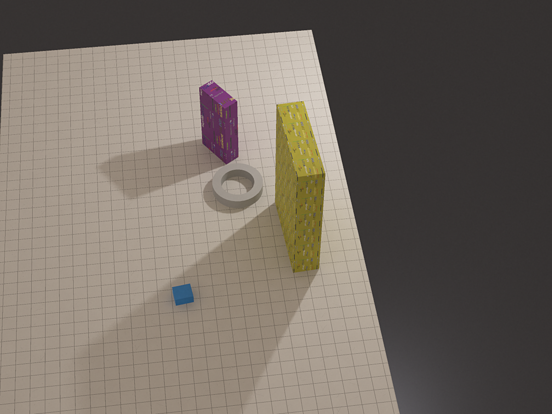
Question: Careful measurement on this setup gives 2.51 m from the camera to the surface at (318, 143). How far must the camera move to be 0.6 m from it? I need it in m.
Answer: 1.91 m

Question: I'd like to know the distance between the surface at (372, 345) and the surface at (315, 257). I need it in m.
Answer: approximately 0.22 m

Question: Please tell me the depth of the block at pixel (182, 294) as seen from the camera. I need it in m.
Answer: approximately 2.21 m

